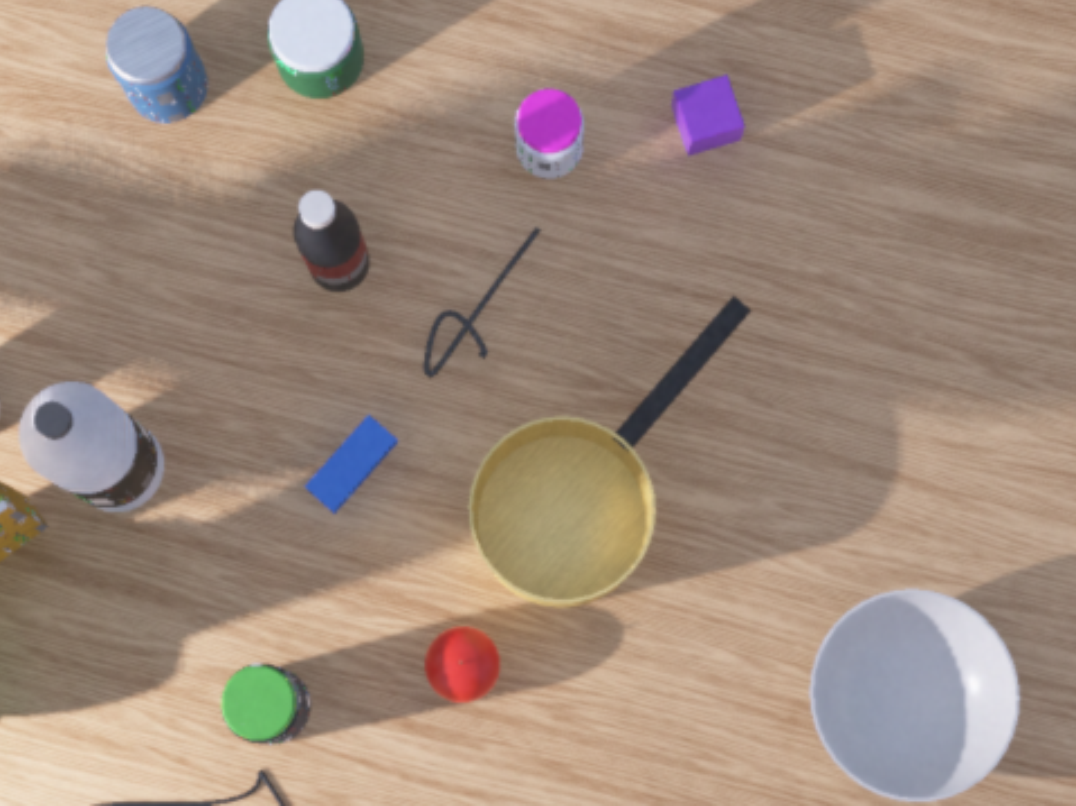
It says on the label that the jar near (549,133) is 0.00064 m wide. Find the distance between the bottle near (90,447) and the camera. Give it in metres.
Approx. 2.02 m.
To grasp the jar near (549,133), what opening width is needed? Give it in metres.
That 0.00064 m doesn't fit this picture. I'd estimate 0.06 m.
